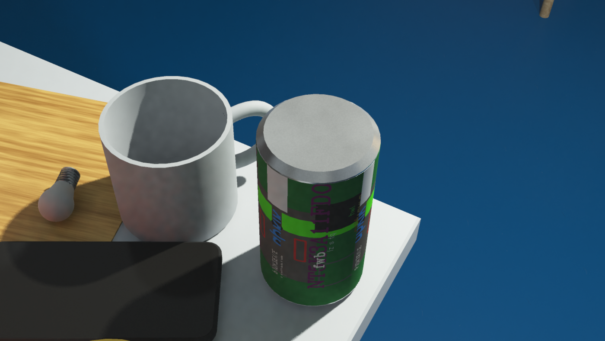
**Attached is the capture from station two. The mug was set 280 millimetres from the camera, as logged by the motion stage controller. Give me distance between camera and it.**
The answer is 280 millimetres.

